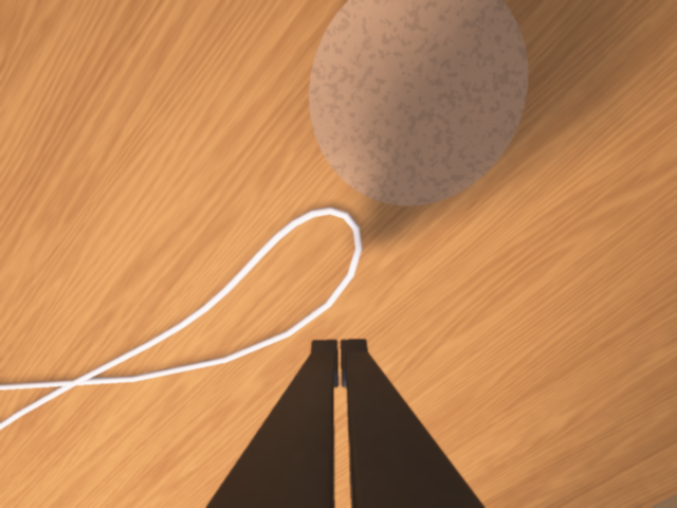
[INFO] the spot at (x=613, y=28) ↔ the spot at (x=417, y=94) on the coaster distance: 77 mm
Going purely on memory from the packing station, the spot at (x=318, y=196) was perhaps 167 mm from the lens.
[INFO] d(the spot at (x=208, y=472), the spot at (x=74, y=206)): 181 mm
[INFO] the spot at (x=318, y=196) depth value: 159 mm
